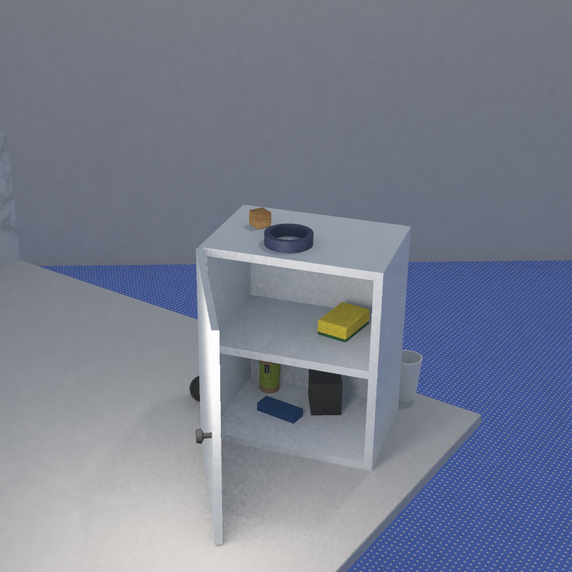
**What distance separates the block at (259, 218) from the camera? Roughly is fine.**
About 207 centimeters.

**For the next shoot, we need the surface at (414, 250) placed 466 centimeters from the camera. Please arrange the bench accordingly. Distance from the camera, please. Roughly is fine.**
About 474 centimeters.

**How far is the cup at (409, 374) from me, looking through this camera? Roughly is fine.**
About 229 centimeters.

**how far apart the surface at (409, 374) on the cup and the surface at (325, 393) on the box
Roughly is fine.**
About 21 centimeters.

